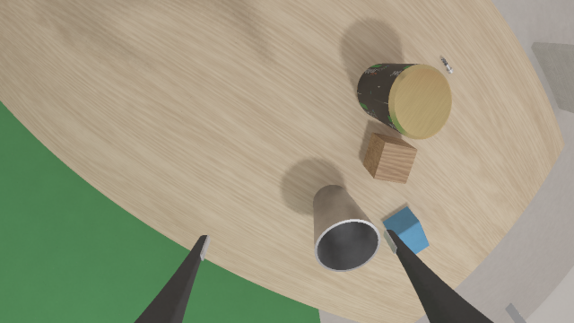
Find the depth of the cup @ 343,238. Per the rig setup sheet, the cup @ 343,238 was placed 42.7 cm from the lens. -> 42.7 cm
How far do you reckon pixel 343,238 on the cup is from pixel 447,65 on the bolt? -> about 36.3 cm
